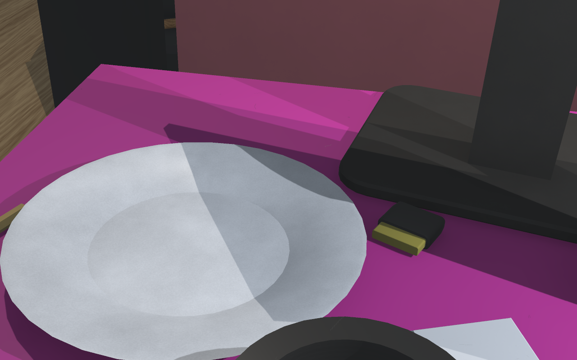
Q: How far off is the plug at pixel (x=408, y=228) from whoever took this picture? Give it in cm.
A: 41 cm
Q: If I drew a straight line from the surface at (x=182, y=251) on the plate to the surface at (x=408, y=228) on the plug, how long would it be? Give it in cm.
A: 13 cm
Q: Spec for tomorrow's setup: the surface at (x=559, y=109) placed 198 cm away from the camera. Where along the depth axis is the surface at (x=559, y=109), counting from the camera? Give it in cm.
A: 44 cm
